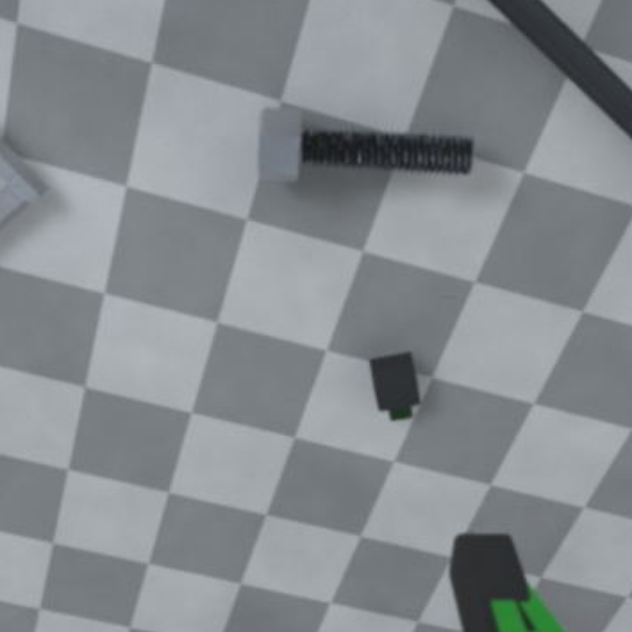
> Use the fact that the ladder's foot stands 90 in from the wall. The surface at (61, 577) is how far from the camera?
about 13.6 in
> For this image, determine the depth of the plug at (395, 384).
about 11.6 in
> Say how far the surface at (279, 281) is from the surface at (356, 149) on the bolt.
about 2.2 in
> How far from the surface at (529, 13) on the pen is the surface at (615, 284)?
about 3.8 in
